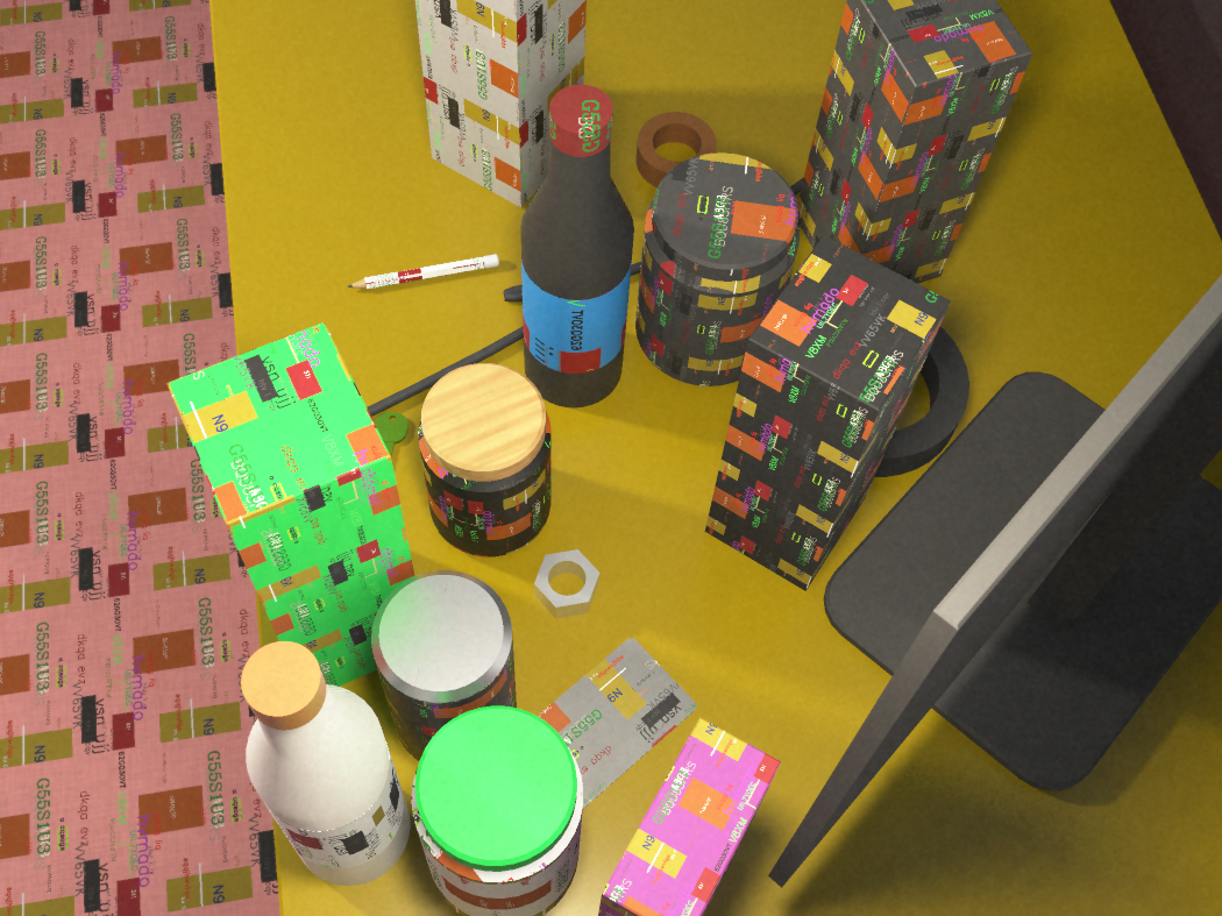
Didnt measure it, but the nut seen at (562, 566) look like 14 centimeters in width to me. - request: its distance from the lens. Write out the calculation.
Physical size ≈ 3.6 cm
Opposite edges: (534, 589), (599, 578)
Apparent size = √((599 - 534)² + (589 - 578)²) = 66 px
Focal length ≈ 1460 px
Depth = focal length · physical size / apparent size = 1460 · 3.6 / 66 = 79.6 cm
